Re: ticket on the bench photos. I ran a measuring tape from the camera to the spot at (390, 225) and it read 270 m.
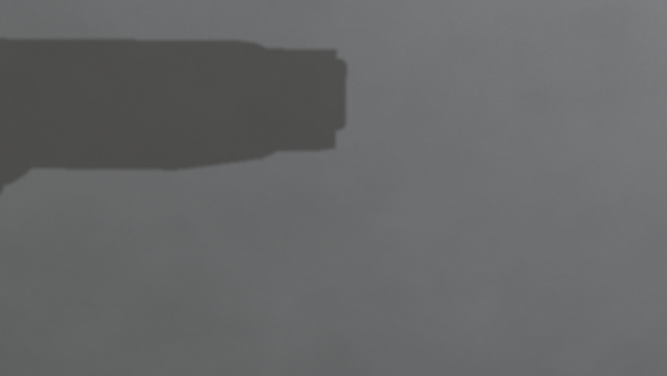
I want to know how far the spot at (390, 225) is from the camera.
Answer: That 270 m doesn't fit this picture. I'd estimate 271 mm.
